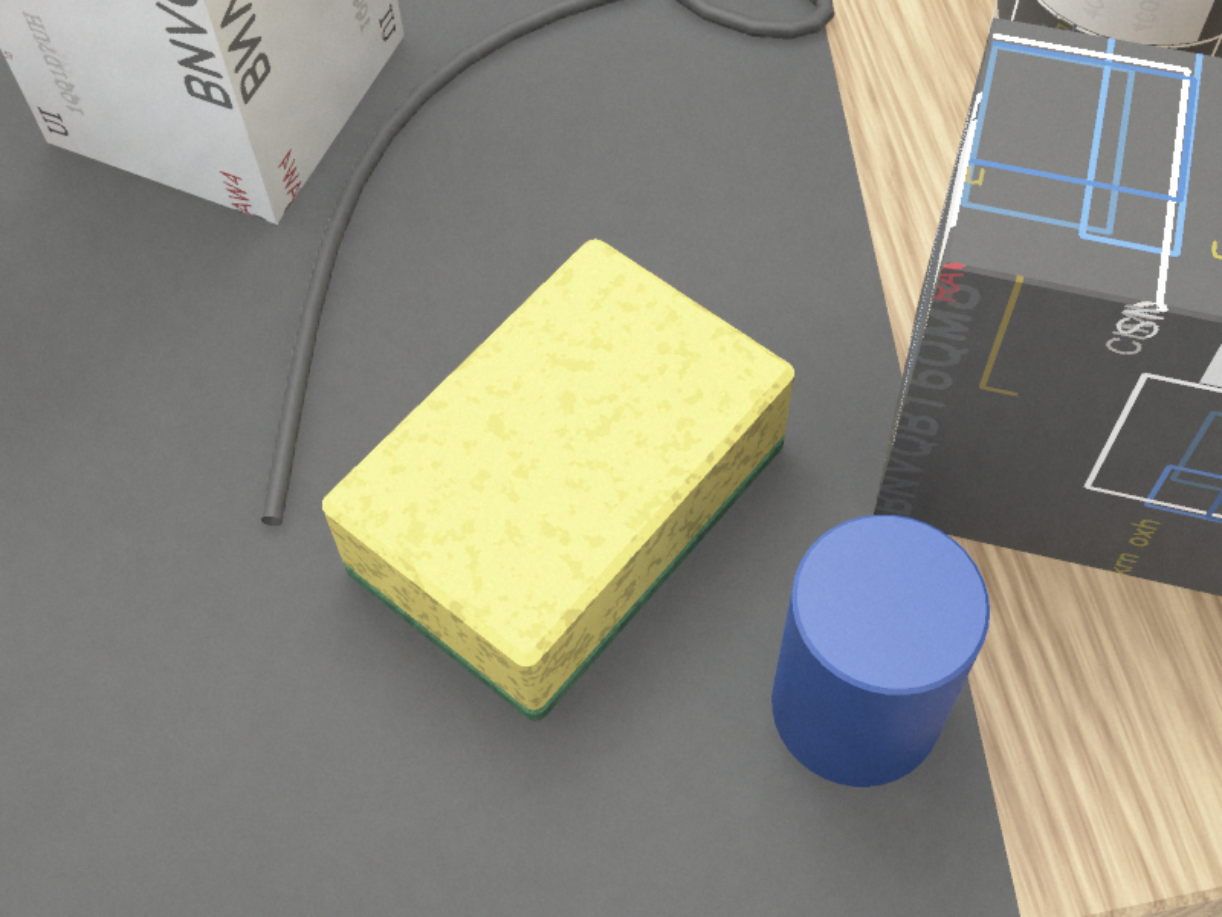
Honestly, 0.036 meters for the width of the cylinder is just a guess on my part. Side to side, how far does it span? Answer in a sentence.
The physical width of the cylinder comes out to 0.035 meters.
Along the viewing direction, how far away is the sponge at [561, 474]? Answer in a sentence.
The depth at the sponge at [561, 474] is 0.338 meters.
